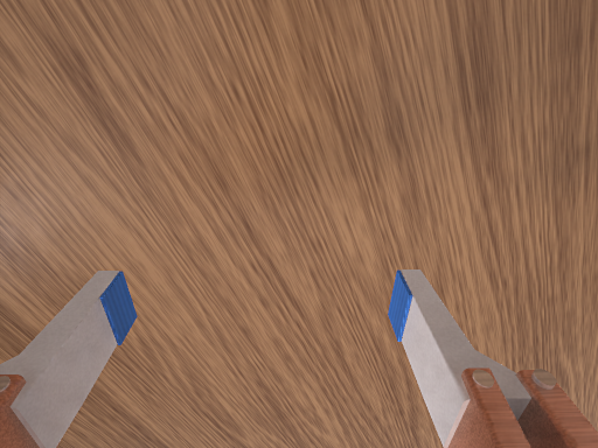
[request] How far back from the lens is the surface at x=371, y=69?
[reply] 0.133 m
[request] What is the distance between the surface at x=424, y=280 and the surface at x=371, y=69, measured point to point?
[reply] 0.089 m
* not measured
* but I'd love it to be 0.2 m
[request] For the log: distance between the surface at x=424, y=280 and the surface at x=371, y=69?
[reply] 0.089 m
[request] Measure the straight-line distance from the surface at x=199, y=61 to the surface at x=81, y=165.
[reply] 0.076 m
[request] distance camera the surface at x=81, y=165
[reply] 0.149 m
